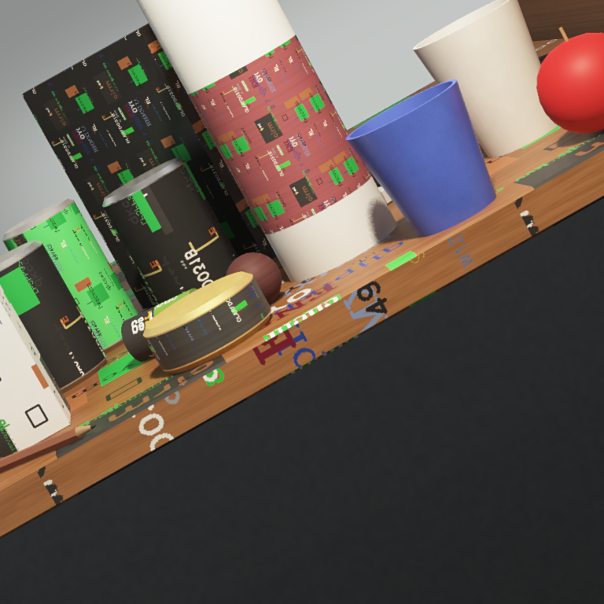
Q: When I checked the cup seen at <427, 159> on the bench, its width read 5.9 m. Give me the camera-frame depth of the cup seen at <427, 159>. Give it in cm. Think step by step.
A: 5.9 m can't be right, so I'll go by the picture.
Physical size ≈ 6.9 cm
Edges: (382, 187), (476, 138)
Size in pixels = √((476 - 382)² + (187 - 138)²) = 106 px
Focal length ≈ 1850 px
Distance from the camera = focal length × physical size / size in pixels = 1850 × 6.9 / 106 = 120.4 cm
